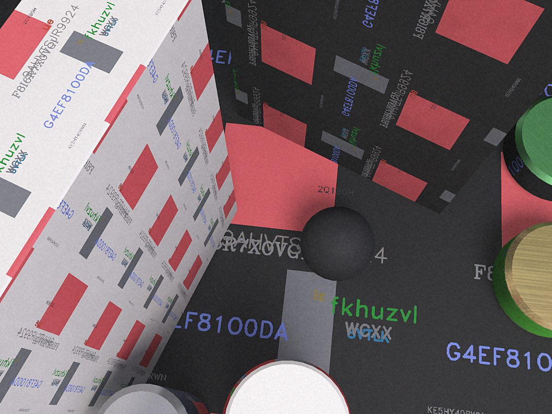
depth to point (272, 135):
516 millimetres
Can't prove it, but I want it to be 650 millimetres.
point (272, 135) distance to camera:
516 millimetres
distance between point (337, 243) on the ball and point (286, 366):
134 millimetres
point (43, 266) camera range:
213 millimetres
